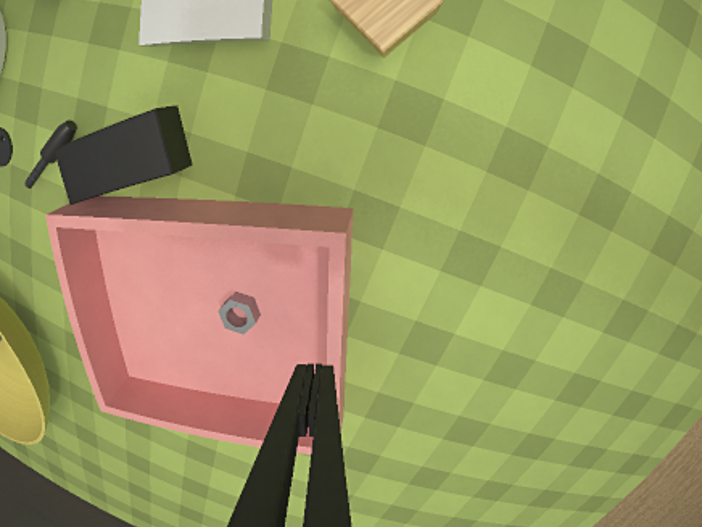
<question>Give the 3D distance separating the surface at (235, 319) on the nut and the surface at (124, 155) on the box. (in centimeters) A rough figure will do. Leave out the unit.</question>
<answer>11</answer>
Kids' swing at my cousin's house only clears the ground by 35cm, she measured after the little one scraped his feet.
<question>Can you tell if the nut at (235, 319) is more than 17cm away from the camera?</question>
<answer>yes</answer>
